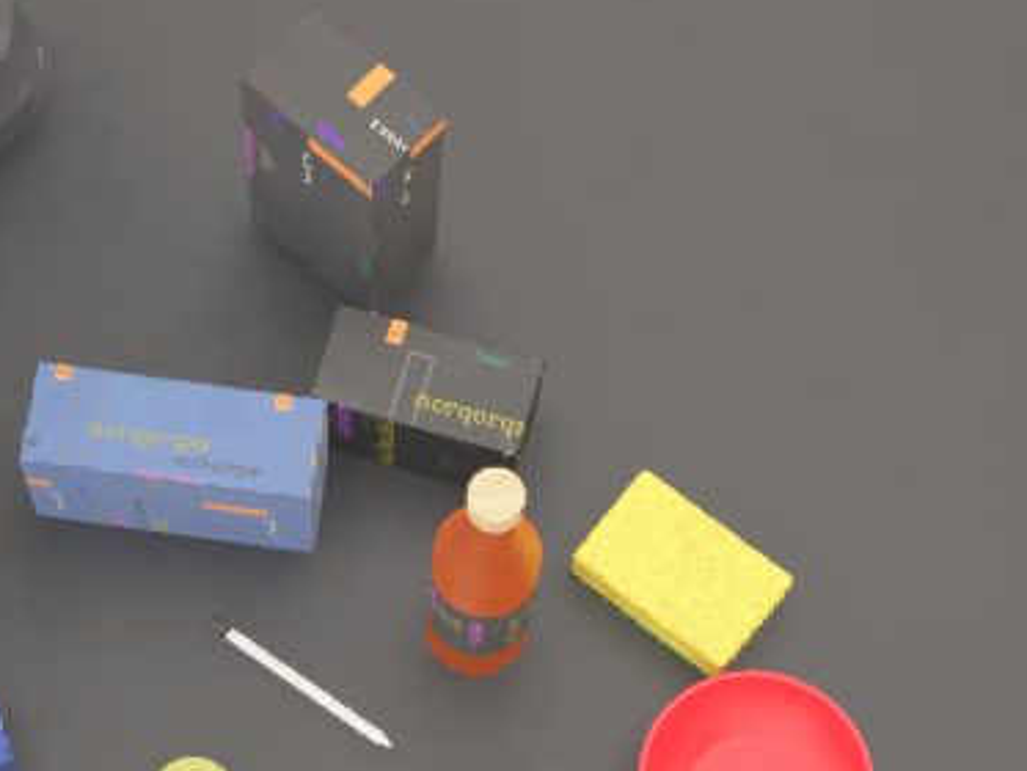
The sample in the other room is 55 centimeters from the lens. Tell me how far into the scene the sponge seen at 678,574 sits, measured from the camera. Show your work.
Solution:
True size ≈ 7.7 cm
Edge pixels: (640, 627), (717, 523)
Apparent size = √((717 - 640)² + (627 - 523)²) = 129 px
Focal length ≈ 2610 px
Distance from the camera = focal length × true size / apparent size = 2610 × 7.7 / 129 = 155.8 cm
